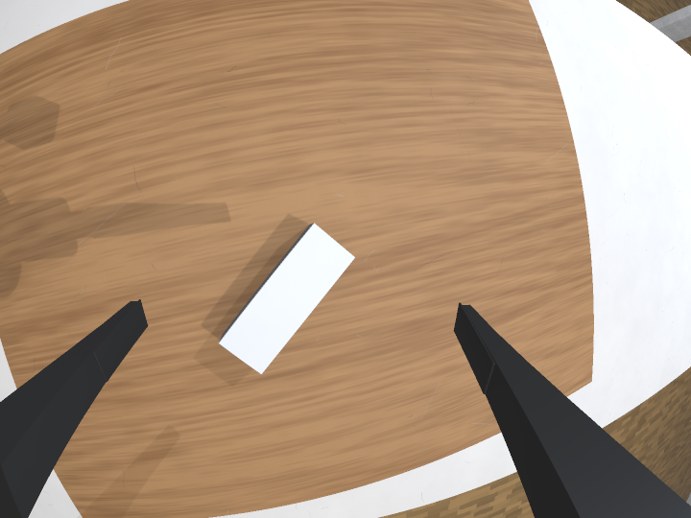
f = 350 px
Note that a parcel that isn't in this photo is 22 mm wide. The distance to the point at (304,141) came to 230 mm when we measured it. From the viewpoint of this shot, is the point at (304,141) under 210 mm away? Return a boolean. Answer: false
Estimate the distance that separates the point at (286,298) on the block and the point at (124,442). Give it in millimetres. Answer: Between the point at (286,298) on the block and the point at (124,442), the distance is 179 mm.
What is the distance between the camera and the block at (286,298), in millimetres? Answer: The z-distance from the camera to the block at (286,298) is 211 mm.
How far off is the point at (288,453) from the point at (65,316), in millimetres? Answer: In the real scene, the point at (65,316) and the point at (288,453) are separated by 195 mm, point to point.
